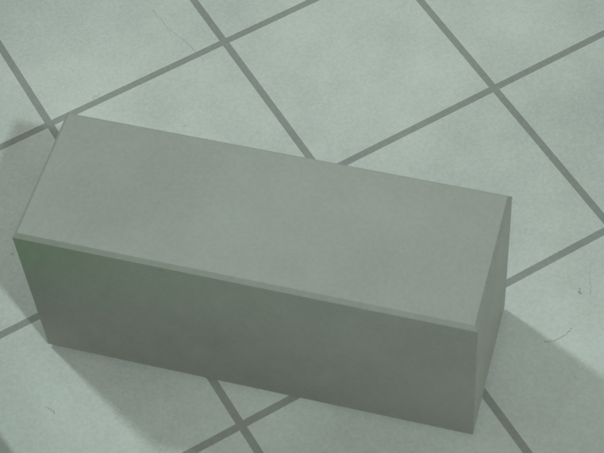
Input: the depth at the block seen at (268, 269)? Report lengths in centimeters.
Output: ~34.4 cm
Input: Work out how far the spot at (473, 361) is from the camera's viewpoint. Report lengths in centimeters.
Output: ~34.4 cm
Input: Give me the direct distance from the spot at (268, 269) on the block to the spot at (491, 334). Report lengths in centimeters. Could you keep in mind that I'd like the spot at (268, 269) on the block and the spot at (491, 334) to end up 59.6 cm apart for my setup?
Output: ~5.2 cm
